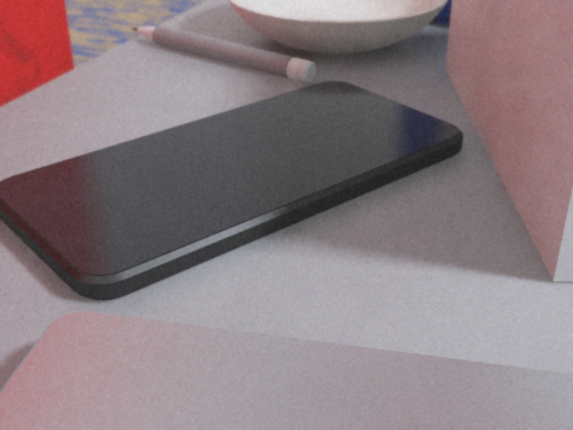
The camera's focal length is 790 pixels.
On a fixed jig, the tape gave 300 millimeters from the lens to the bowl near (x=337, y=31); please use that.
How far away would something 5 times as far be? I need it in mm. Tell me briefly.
It works out to 1500 millimeters.
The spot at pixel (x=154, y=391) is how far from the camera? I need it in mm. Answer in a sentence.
Along the camera's viewing axis, the spot at pixel (x=154, y=391) is 140 millimeters out.
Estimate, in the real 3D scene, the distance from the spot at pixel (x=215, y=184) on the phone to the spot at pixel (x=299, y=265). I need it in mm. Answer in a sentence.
The segment joining the spot at pixel (x=215, y=184) on the phone and the spot at pixel (x=299, y=265) has a length of 38 millimeters.
